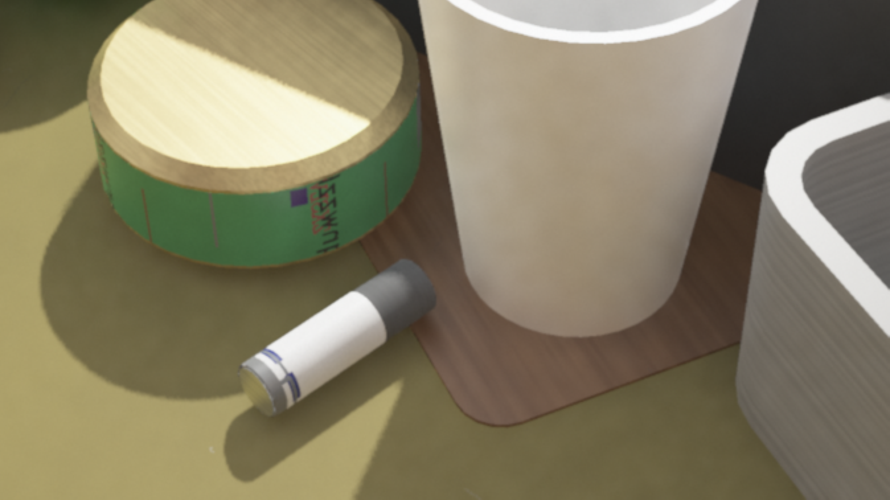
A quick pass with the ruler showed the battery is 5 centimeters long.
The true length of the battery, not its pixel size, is 5 centimeters.
